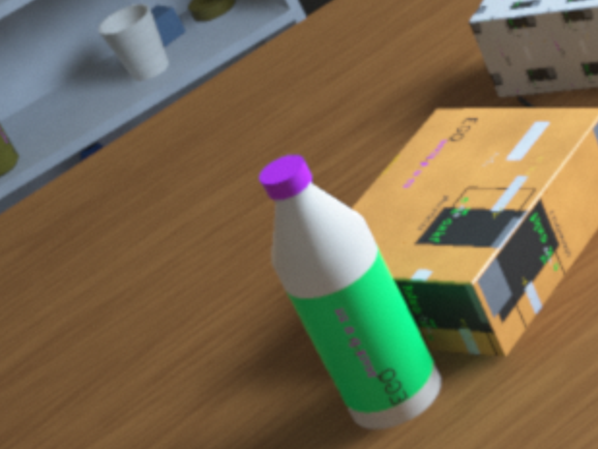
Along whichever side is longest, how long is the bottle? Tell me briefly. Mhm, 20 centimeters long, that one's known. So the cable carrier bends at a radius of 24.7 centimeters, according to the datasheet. Based on your figure, 20 centimeters.
